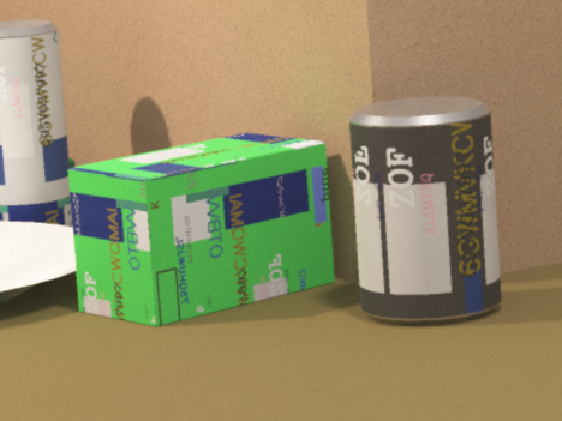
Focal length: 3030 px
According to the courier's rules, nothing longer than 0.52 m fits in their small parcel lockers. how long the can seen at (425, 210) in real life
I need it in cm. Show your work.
Depth ~ 157.7 cm
Edges: (418, 97), (432, 326)
Span in the image = sqrt((432 - 418)**2 + (326 - 97)**2) = 229 px
Real span = depth * span in the image / focal length = 157.7 * 229 / 3030 = 11.9 cm
